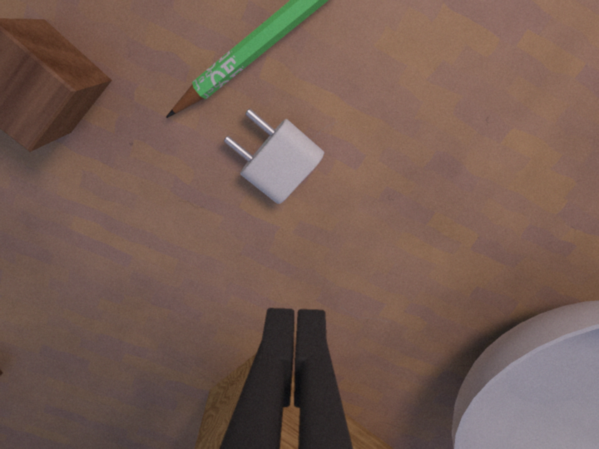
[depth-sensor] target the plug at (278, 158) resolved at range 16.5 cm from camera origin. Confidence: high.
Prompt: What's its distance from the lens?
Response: 16.5 cm

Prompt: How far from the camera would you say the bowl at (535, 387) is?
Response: 23.3 cm

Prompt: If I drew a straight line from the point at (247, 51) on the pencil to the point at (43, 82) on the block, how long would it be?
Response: 7 cm

